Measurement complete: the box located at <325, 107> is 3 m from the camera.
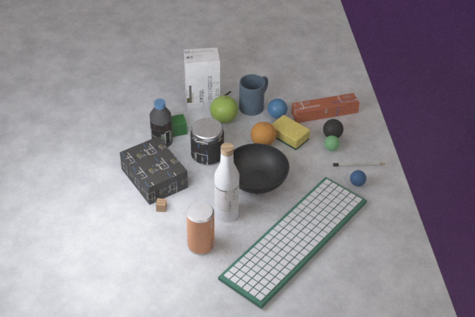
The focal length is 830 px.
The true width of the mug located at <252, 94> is 0.09 m.
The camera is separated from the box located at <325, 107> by 3 m.
